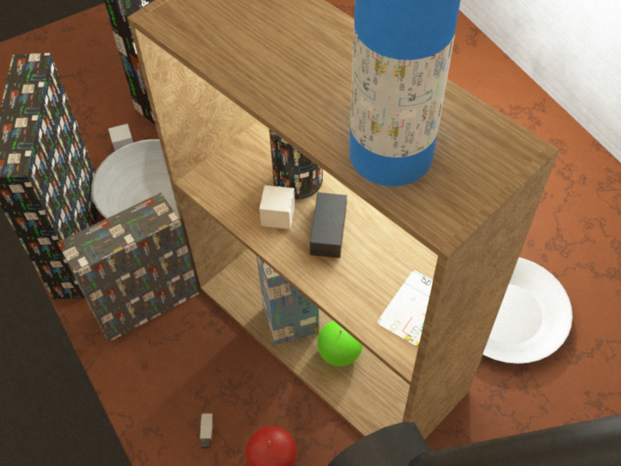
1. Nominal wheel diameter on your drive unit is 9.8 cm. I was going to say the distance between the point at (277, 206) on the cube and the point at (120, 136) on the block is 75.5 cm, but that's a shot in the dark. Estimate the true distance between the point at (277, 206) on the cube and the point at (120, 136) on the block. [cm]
around 54.6 cm
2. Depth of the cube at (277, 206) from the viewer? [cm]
around 98.6 cm
